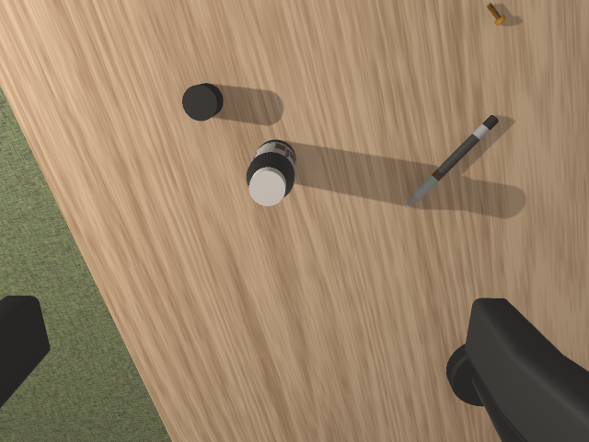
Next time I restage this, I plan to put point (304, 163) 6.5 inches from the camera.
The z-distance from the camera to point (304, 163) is 17.8 inches.
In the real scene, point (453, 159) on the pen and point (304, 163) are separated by 6 inches, point to point.
